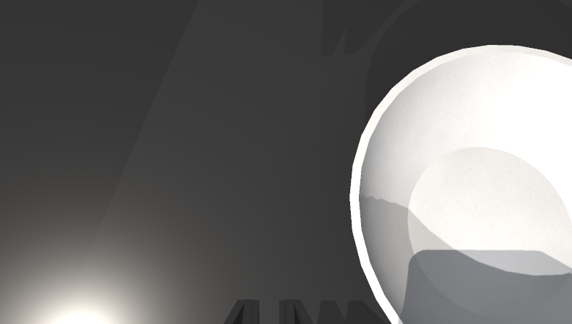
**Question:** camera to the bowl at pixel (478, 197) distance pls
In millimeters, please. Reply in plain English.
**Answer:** I'd say 200 millimeters.

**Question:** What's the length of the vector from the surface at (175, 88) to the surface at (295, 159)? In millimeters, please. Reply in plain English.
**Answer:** Estimated: 57 millimeters.

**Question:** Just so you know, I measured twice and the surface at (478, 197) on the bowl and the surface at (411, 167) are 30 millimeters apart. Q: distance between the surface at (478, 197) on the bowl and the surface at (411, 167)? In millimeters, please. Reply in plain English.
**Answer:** It comes to 30 millimeters.

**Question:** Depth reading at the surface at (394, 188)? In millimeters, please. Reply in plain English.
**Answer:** 192 millimeters from the camera.

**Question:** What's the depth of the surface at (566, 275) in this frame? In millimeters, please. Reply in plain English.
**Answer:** That's 195 millimeters.

